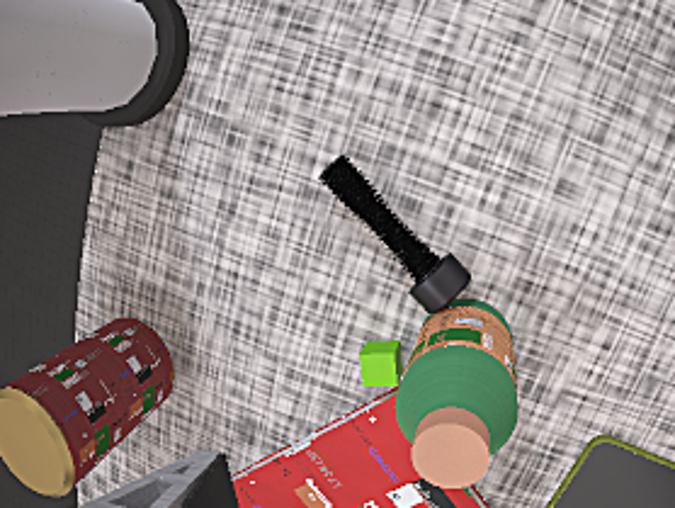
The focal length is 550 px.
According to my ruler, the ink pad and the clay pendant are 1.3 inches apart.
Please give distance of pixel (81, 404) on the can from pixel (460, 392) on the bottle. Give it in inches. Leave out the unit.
8
